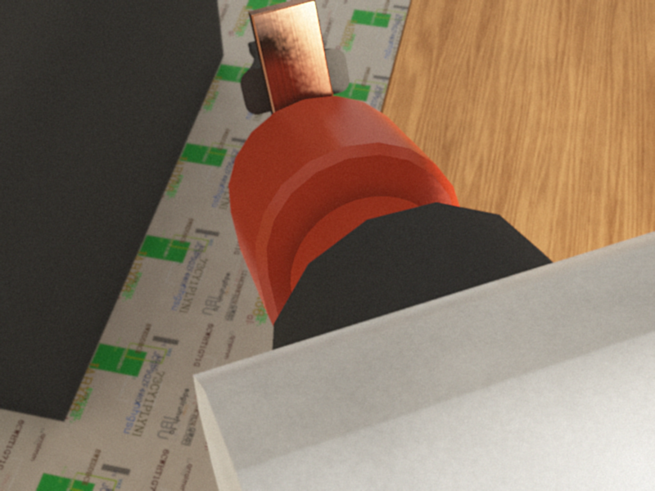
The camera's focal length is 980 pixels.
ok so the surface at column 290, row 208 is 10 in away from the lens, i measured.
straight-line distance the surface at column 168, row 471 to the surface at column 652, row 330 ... 43 in
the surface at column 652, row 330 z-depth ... 5.7 in
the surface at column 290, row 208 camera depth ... 10 in
